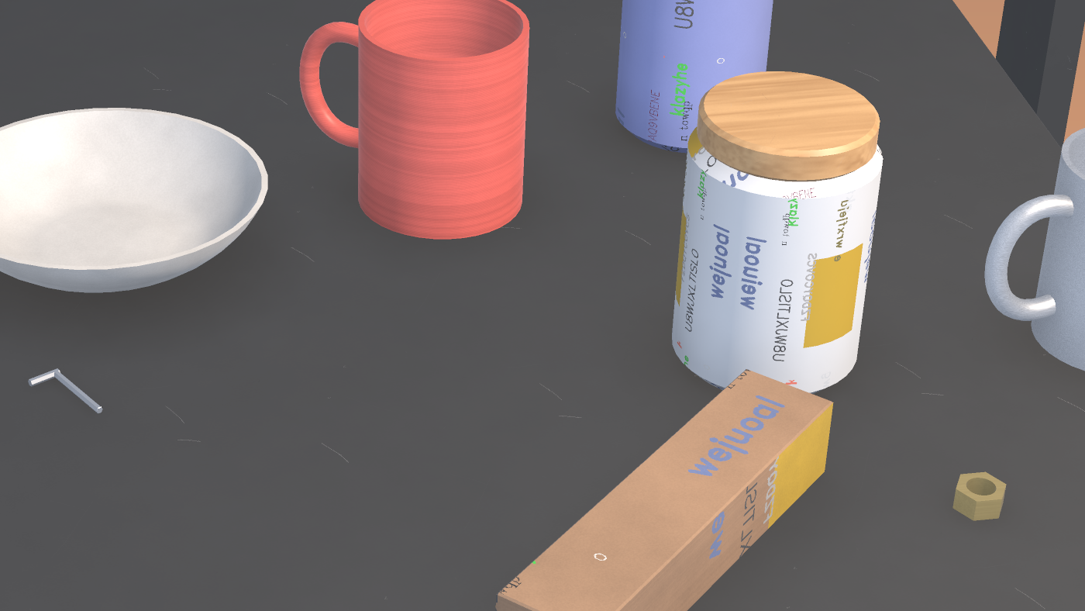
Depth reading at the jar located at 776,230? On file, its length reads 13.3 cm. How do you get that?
Physical size ~ 13.3 cm (from the question)
Edges: (766, 376), (791, 72)
Size in the image = sqrt((791 - 766)**2 + (376 - 72)**2) = 305 px
Focal length ~ 2400 px
Depth = focal length * physical size / size in the image = 2400 * 13.3 / 305 = 104.7 cm
